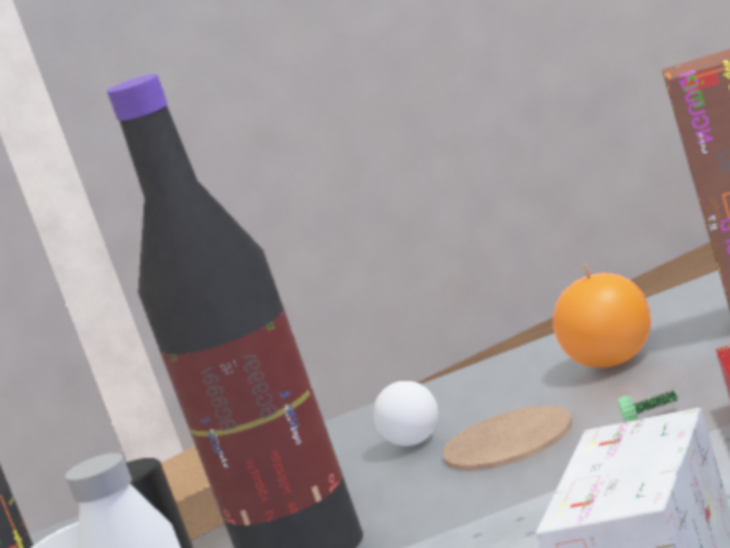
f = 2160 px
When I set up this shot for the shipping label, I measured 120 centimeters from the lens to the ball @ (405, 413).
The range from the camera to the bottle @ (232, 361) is 106 centimeters.
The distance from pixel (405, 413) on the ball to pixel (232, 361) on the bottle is 17 centimeters.
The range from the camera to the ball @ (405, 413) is 120 centimeters.
